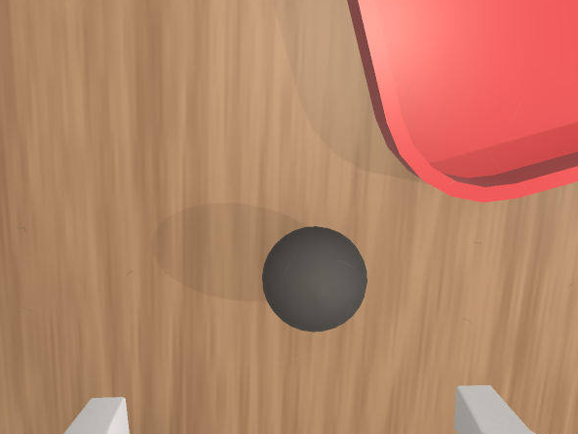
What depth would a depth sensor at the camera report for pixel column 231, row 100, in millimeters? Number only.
222
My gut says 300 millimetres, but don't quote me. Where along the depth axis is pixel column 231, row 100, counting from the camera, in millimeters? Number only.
222
